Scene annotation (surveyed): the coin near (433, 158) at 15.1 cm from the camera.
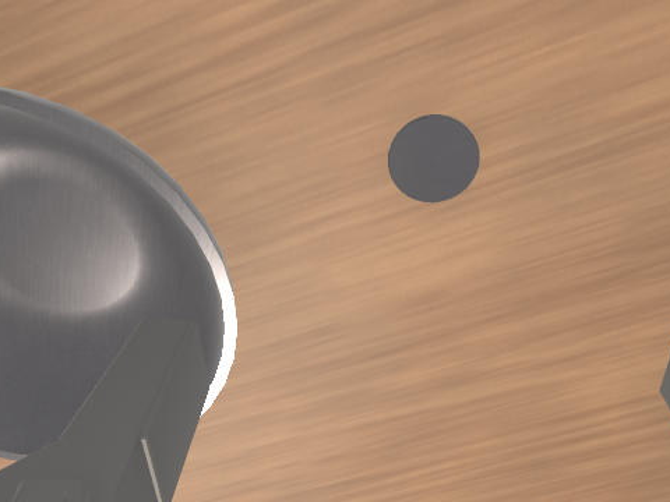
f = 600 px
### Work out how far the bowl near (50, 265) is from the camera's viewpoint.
Approx. 17 cm

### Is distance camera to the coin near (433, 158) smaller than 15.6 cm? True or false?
True

